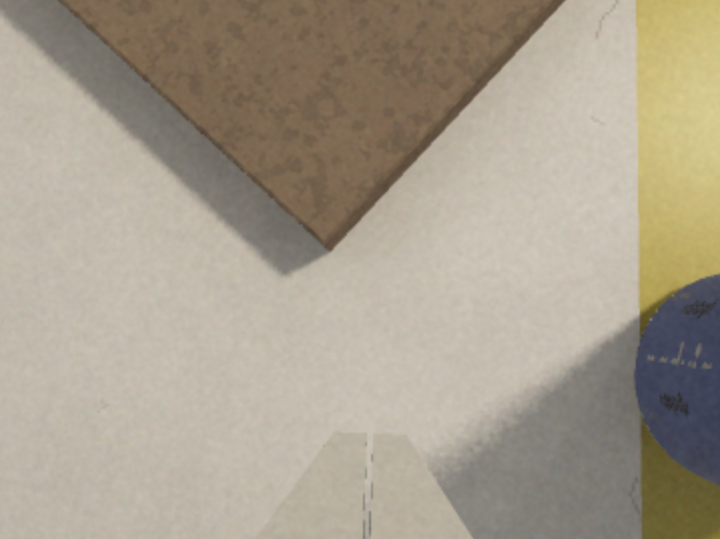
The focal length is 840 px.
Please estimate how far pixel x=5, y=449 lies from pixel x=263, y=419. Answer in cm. approx. 6.7 cm
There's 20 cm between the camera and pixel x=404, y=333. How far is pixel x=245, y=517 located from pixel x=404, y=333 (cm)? approx. 5.7 cm
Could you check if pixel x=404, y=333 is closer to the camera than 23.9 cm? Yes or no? yes
